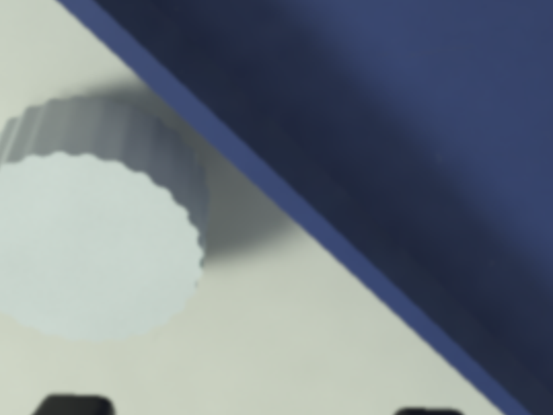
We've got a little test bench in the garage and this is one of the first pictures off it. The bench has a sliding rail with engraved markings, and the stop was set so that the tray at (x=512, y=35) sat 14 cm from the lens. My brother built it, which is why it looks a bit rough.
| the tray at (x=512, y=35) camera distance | 14 cm |
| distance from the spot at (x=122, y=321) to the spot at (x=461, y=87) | 6.3 cm |
